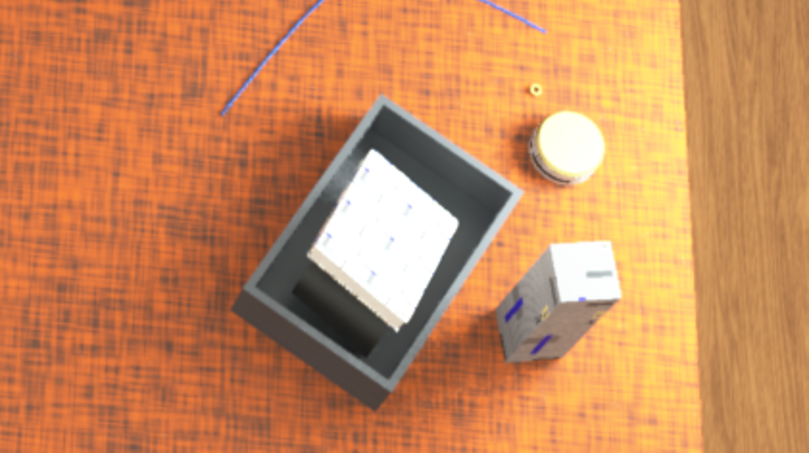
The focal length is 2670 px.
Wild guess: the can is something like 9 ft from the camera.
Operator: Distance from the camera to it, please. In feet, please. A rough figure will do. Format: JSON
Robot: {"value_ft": 10}
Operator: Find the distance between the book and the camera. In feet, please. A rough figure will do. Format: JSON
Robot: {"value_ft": 10}
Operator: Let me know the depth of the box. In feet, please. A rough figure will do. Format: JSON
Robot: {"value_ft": 9}
